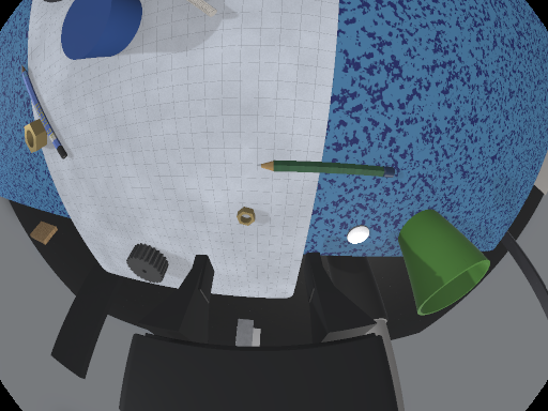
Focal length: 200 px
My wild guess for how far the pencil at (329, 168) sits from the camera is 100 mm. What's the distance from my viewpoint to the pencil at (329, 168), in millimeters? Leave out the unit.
130

